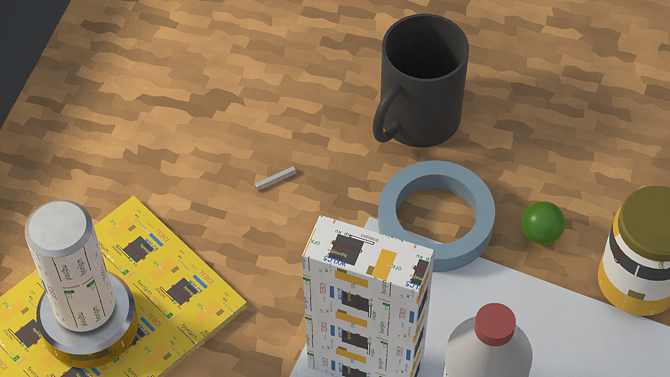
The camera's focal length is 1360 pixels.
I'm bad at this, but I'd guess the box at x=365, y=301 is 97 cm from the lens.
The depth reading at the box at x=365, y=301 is 105.6 cm.
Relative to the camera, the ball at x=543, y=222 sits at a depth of 123.3 cm.
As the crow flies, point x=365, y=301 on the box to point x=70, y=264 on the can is 23.3 cm.
